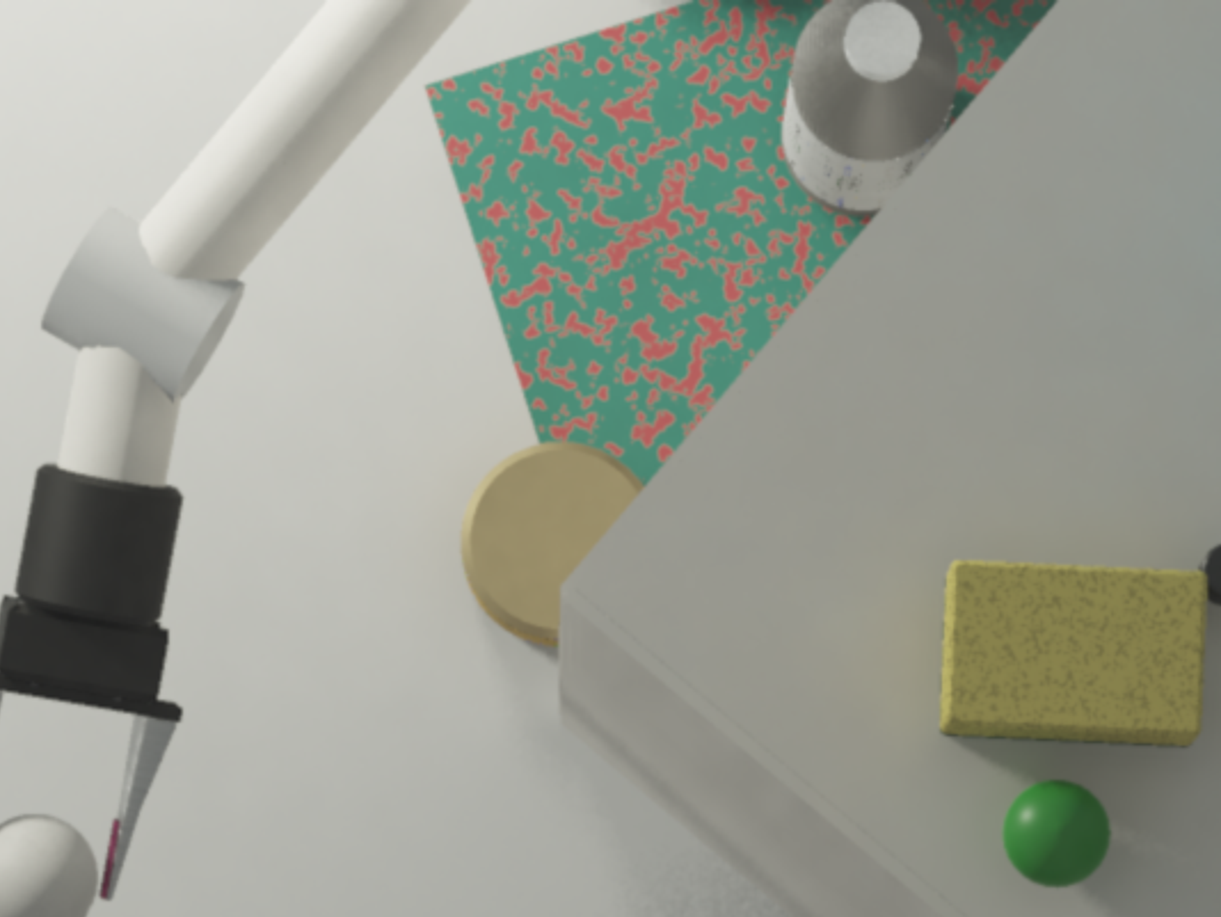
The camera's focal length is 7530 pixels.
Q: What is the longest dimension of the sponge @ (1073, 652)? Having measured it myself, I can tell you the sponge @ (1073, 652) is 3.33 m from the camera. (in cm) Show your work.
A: Depth = 333.0 cm, as given
Endpoints: (942, 647), (1202, 659)
Apparent size = sqrt((1202 - 942)^2 + (659 - 647)^2) = 260 px
Real size = depth * apparent size / focal length = 333.0 * 260 / 7530 = 11.5 cm
